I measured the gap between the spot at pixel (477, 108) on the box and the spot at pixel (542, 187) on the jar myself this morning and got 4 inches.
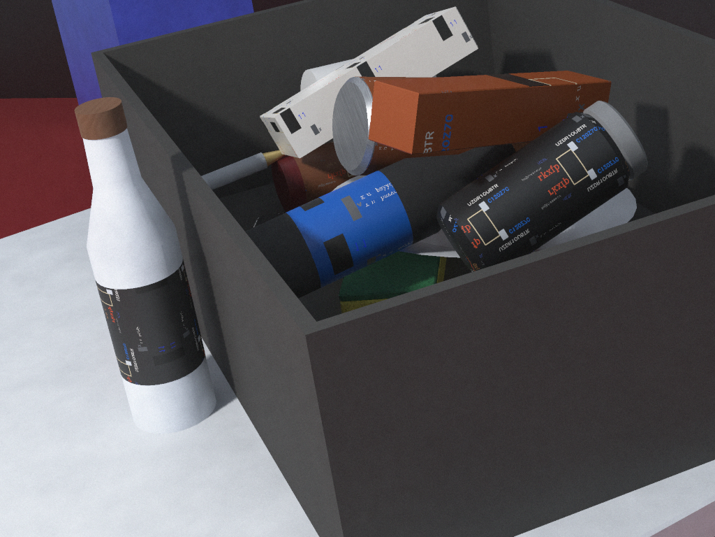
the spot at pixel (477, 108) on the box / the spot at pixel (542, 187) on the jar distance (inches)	4
